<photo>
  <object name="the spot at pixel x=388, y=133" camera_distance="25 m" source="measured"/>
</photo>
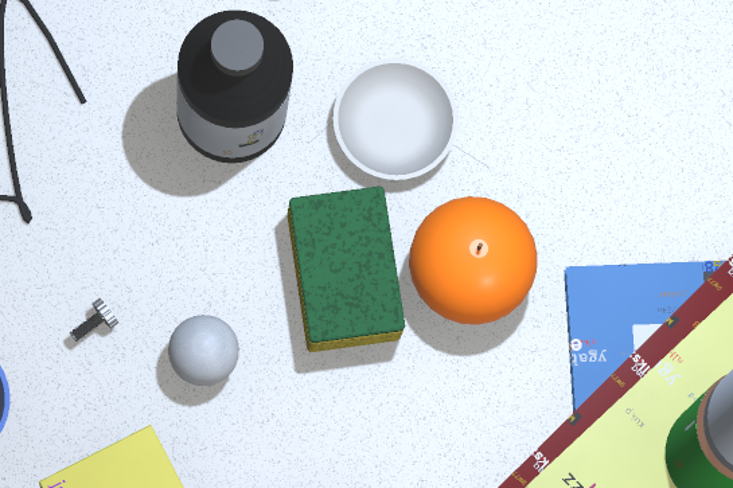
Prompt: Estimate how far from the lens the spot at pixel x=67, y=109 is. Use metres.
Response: Around 1.97 m

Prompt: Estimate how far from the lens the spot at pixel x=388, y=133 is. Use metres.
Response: It looks closer to 1.97 m, so I'd double-check that 25 m.

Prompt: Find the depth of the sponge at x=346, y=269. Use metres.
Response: Around 1.92 m

